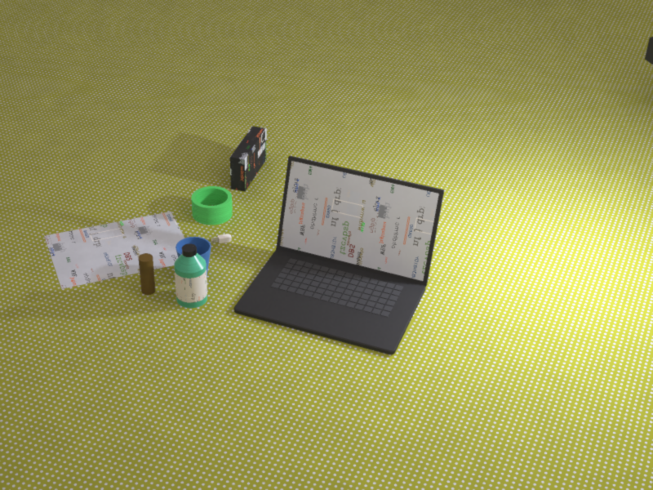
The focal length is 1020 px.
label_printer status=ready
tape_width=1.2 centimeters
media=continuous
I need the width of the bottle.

about 6 centimeters

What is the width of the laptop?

about 35 centimeters

